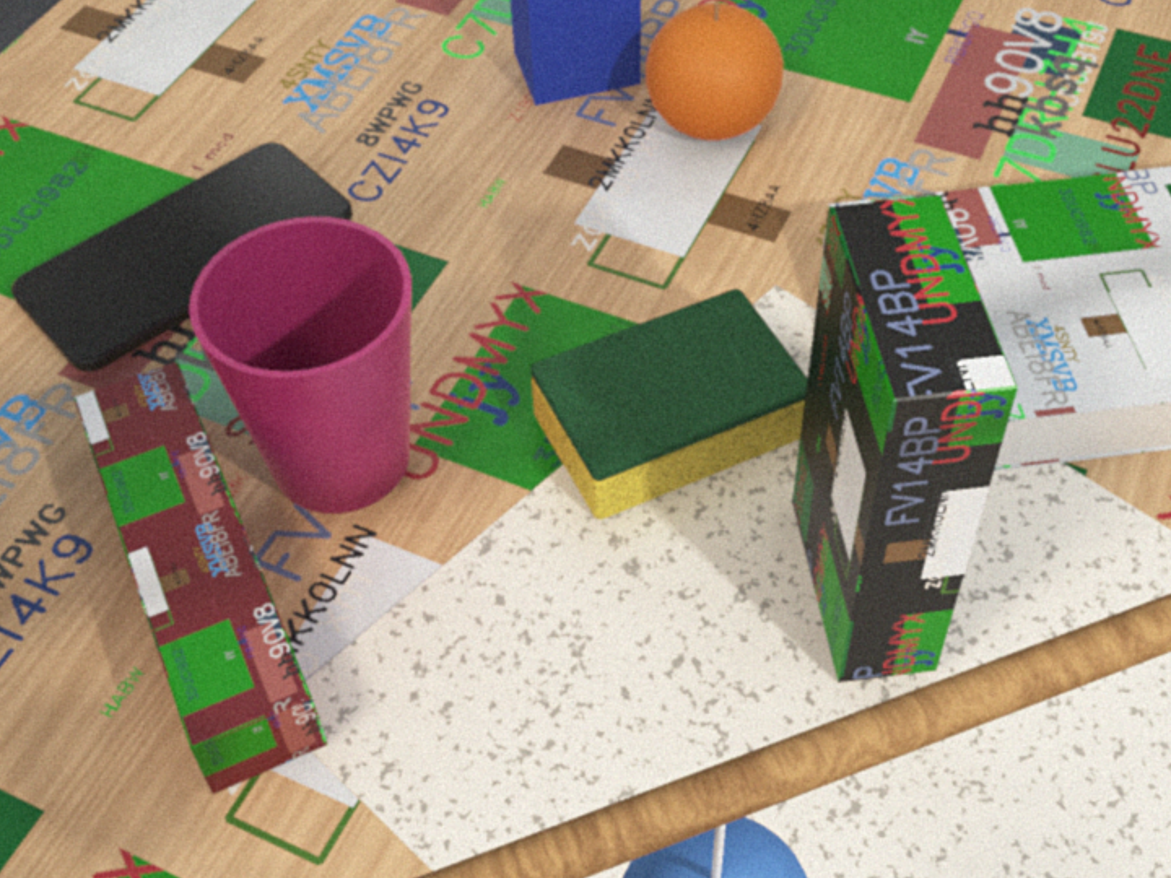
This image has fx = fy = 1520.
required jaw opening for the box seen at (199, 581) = 4.5 centimeters
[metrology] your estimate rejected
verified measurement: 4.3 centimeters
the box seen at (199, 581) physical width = 4.3 centimeters
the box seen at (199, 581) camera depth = 55.5 centimeters
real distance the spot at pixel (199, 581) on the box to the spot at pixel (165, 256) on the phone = 20.8 centimeters
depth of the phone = 70.8 centimeters
